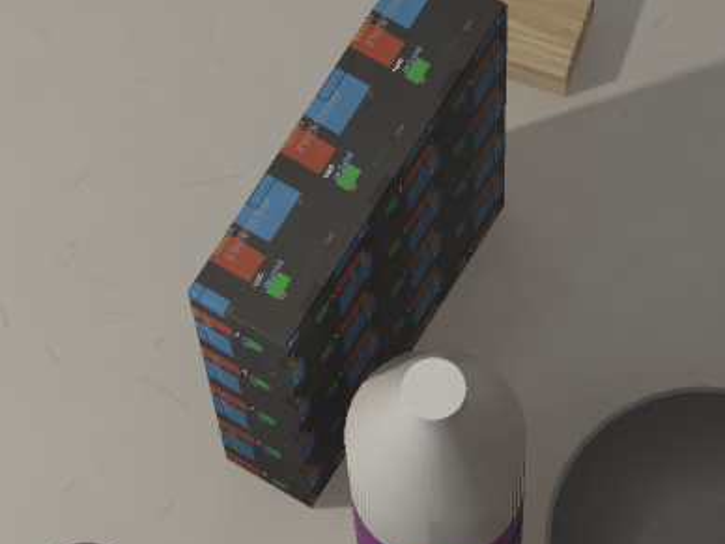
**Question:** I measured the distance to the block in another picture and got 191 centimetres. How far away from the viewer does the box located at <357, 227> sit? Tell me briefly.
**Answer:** About 184 centimetres.

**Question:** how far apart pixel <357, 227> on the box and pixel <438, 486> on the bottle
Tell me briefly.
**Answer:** Roughly 13 centimetres.

